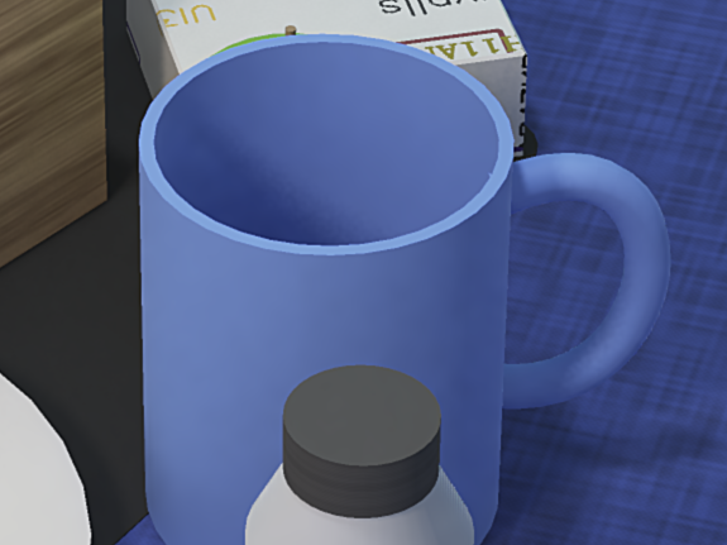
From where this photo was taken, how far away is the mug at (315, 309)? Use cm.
91.3 centimeters

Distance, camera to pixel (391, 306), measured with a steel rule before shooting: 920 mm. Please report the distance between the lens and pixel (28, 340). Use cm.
103.6 centimeters

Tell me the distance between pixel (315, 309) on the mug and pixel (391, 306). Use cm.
1.5 centimeters

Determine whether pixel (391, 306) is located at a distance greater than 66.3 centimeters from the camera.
yes

